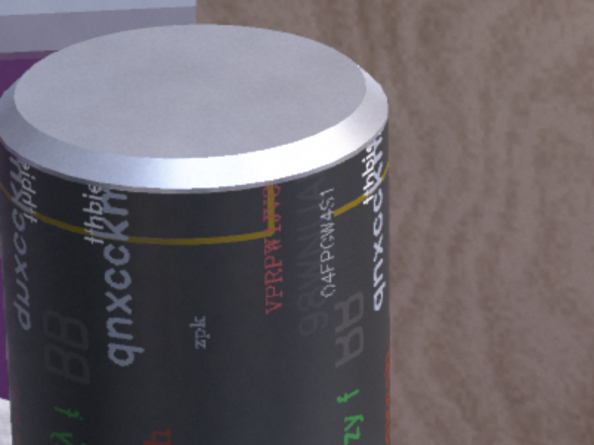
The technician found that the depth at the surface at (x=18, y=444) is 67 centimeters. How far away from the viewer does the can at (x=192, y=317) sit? around 63.1 centimeters
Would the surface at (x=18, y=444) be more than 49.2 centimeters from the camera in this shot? yes
